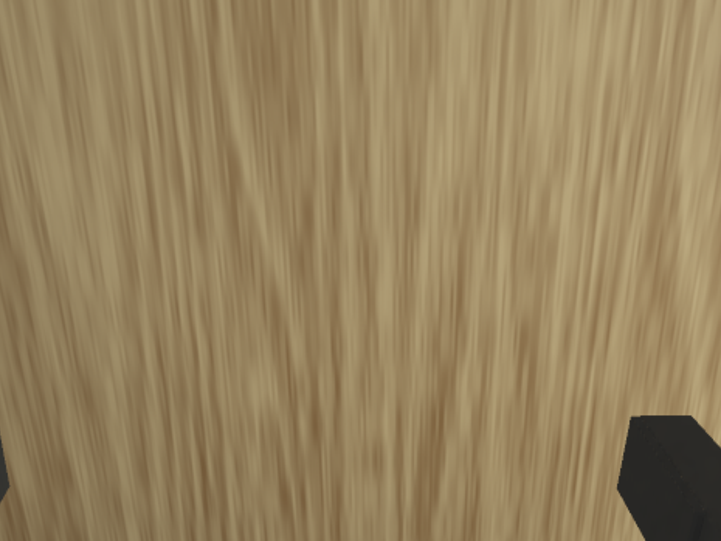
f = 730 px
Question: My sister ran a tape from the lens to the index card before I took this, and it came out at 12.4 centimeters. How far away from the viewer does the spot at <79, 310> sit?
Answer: About 43.4 centimeters from the camera.

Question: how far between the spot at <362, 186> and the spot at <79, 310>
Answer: They're about 18.7 centimeters apart.

